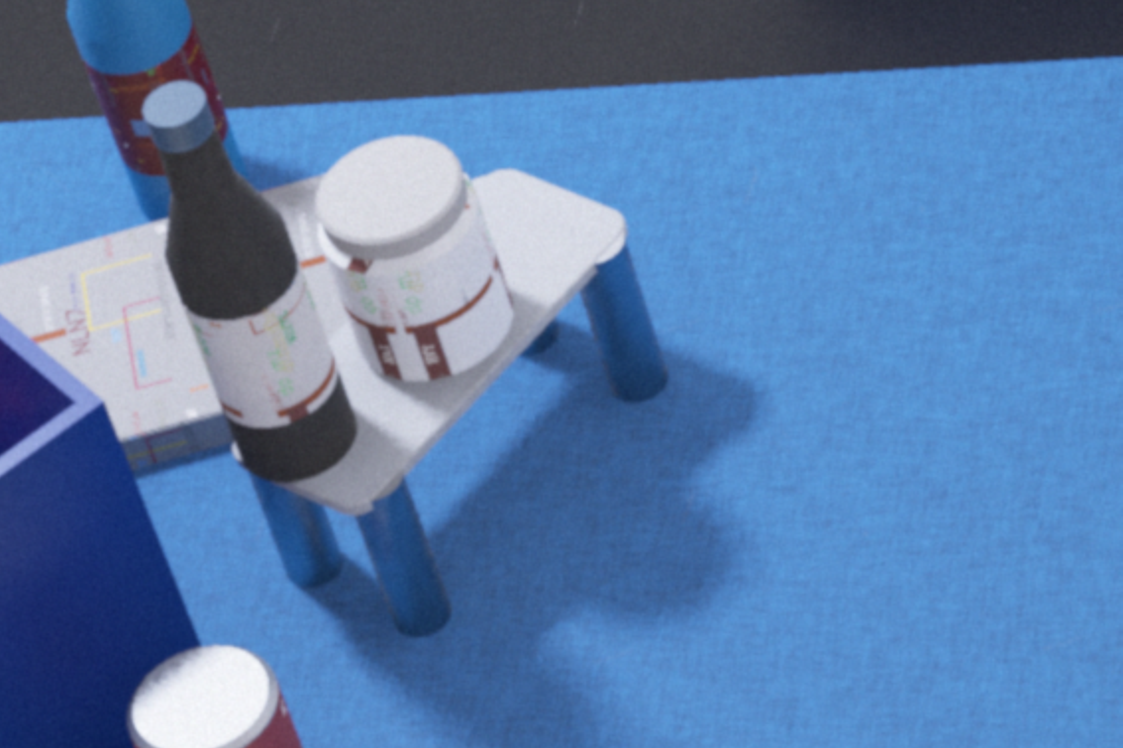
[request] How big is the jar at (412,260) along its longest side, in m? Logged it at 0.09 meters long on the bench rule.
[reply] 0.09 meters
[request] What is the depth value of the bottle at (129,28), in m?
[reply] About 2.81 meters
